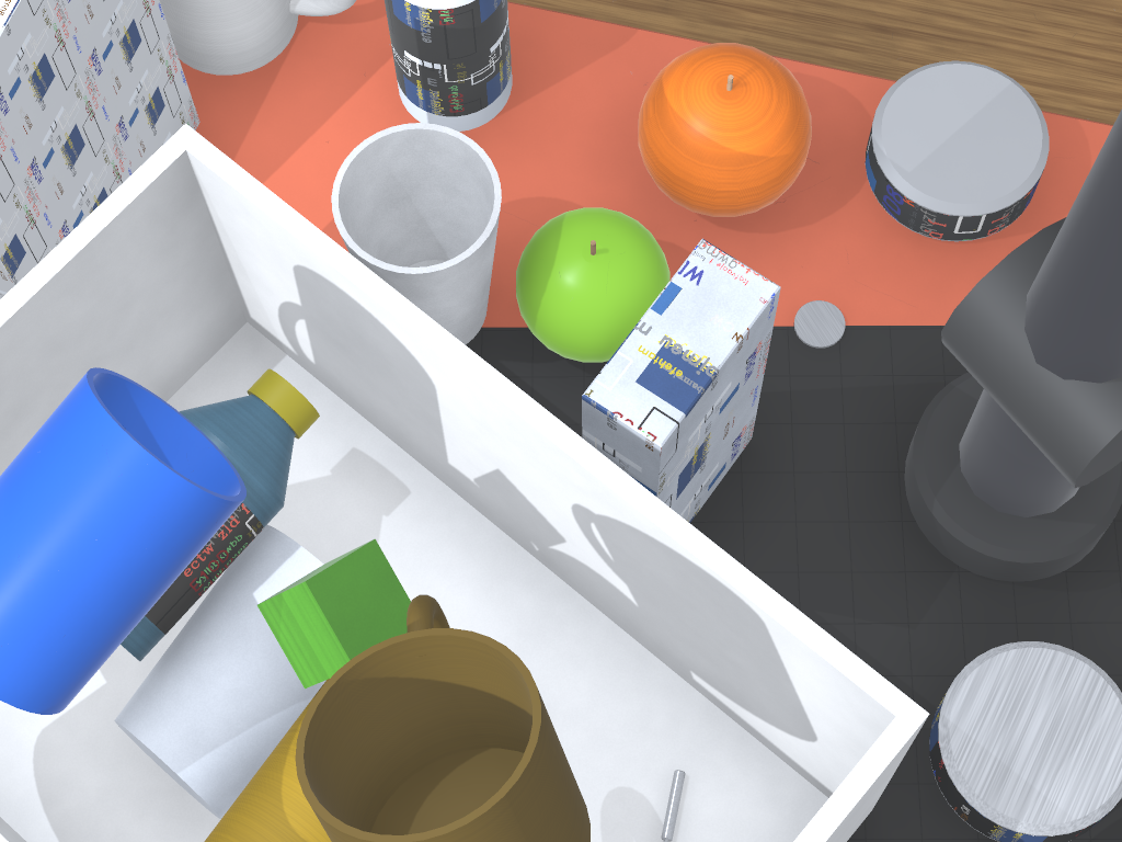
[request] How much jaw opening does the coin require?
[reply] About 2.4 cm
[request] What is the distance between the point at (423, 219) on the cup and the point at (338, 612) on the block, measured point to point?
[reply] About 24.2 cm
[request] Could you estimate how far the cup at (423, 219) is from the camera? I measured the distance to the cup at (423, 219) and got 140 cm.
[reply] 140 cm
